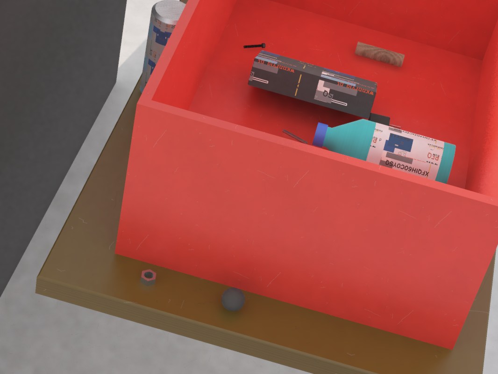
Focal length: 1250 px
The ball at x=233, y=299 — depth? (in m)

1.38

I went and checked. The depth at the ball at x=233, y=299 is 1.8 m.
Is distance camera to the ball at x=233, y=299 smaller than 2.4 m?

yes

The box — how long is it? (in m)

0.21

